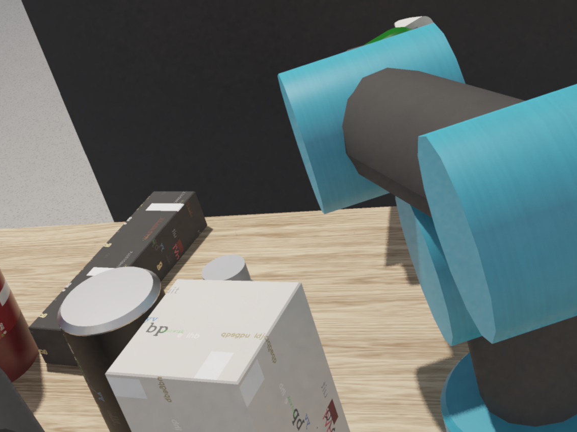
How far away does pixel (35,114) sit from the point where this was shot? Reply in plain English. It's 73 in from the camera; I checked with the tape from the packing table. Based on your figure, 73 in.
